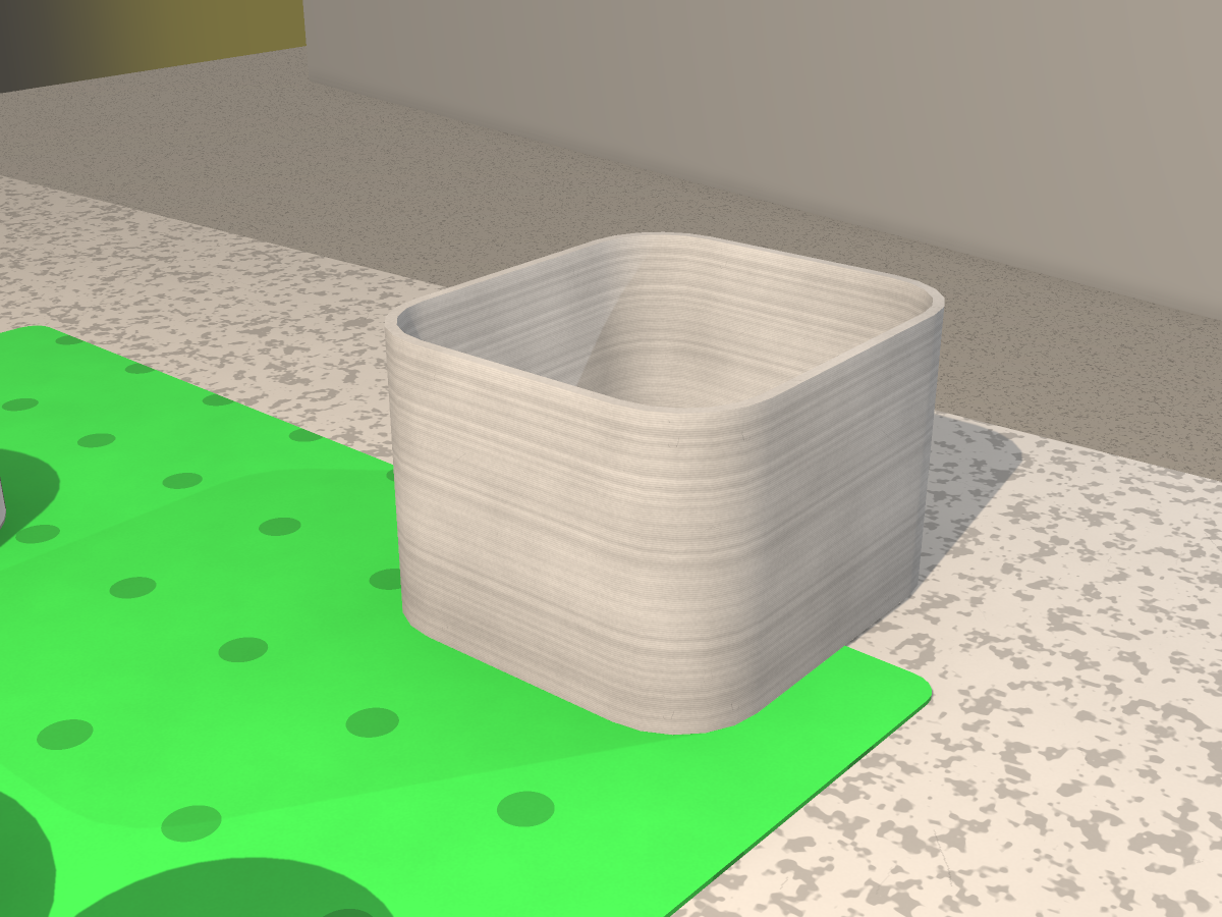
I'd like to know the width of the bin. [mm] 147mm
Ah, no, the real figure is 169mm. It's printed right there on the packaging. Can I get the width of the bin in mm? 169mm
